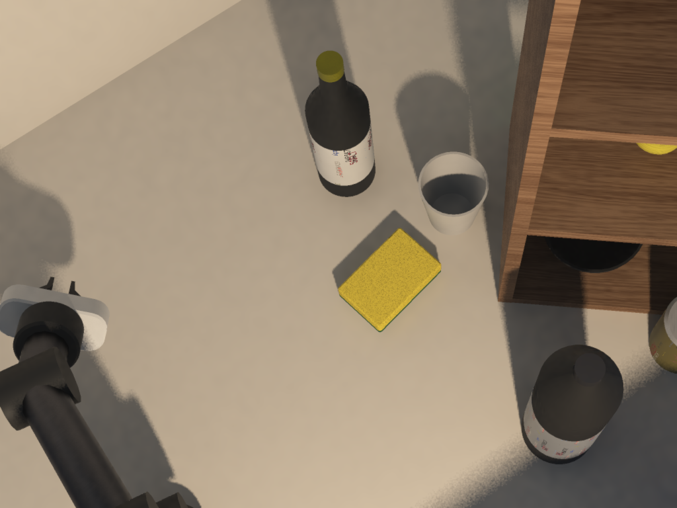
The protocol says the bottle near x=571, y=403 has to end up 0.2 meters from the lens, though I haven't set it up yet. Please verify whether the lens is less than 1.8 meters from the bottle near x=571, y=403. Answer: Yes
